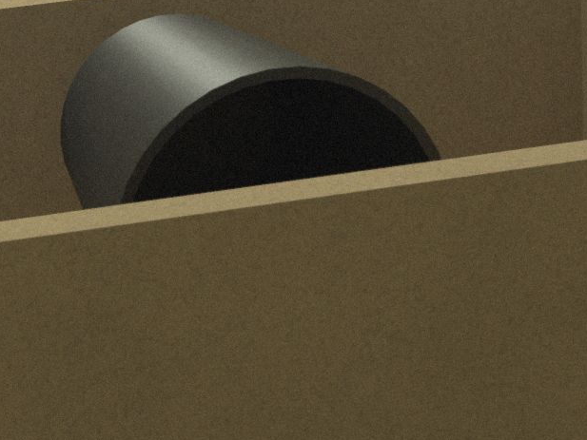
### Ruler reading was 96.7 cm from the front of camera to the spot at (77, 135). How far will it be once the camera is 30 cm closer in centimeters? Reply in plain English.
It works out to 66.7 cm.

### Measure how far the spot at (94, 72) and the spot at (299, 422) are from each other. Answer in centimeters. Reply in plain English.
I get 14.6 cm.

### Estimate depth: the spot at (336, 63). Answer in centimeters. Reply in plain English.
105.2 cm from the camera.

